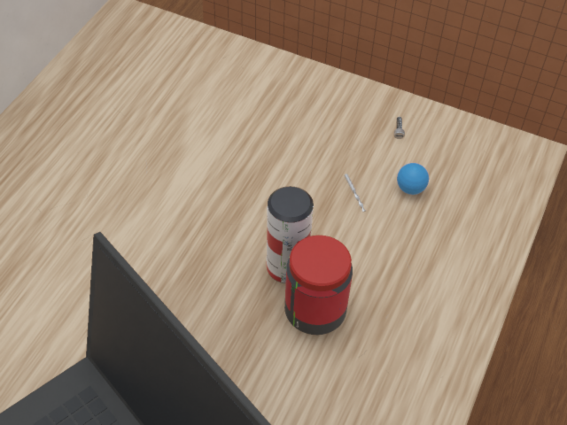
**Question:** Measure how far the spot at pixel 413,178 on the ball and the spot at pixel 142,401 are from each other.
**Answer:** roughly 463 mm

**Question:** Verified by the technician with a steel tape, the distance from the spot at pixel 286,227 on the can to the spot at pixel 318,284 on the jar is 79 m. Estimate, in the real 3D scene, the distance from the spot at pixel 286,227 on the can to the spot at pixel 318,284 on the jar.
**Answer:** That 79 m doesn't fit this picture. I'd estimate 79 mm.

